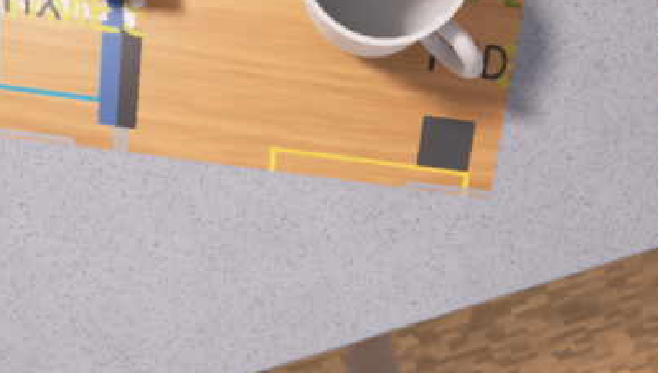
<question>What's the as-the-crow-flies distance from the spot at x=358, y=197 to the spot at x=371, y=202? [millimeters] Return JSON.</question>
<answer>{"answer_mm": 10}</answer>
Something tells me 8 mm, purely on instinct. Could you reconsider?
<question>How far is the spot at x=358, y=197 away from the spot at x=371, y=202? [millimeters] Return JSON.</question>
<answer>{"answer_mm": 10}</answer>
